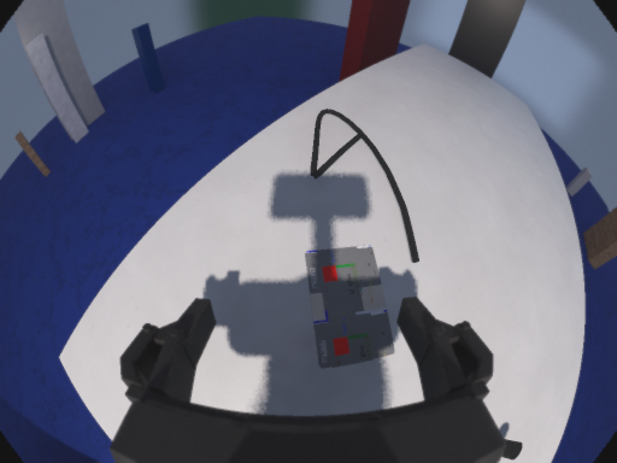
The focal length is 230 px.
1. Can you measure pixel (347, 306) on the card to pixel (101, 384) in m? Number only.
0.213
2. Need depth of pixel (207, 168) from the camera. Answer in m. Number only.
1.015
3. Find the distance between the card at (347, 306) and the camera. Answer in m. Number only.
0.152
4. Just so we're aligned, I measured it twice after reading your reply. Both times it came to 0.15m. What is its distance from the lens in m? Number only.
0.15
